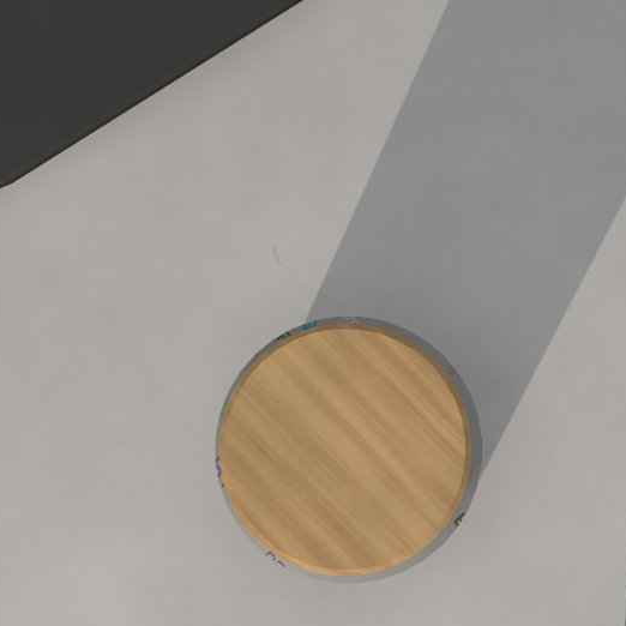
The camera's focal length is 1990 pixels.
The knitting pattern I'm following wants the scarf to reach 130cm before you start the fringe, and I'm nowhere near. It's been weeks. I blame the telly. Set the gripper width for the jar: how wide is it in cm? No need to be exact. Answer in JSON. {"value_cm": 9}
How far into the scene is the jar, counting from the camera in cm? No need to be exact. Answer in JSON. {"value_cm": 64}
